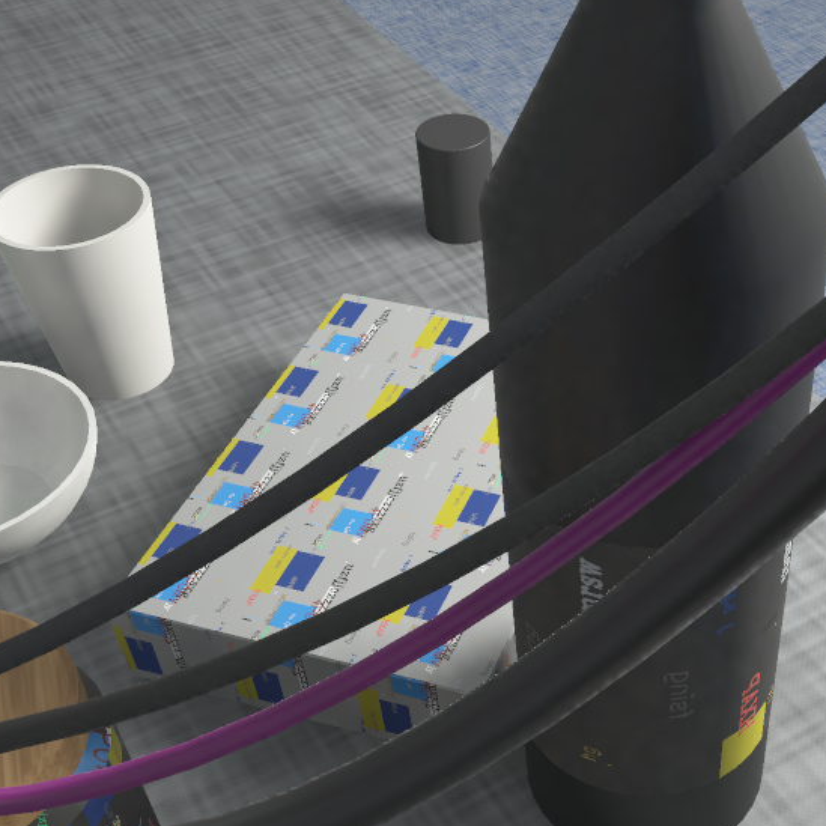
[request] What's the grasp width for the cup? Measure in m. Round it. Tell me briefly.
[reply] 0.06 meters
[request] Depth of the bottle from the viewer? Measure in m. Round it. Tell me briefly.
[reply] 0.32 meters, roughly.
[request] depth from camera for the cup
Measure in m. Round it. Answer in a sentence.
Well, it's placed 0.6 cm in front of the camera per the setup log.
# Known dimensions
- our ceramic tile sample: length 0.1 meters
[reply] About 0.6 meters, going by the photo. Is 0.6 cm a typo?
